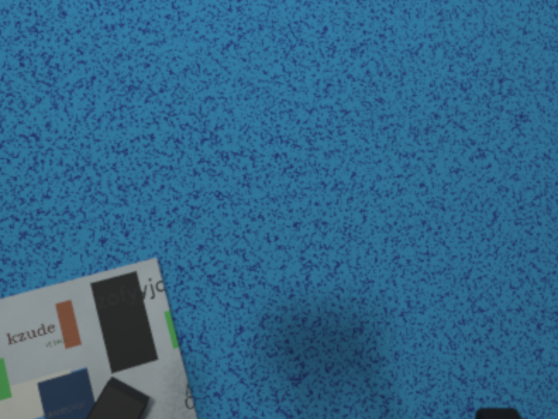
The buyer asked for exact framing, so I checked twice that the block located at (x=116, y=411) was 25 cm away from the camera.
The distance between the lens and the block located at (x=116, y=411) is 25 cm.
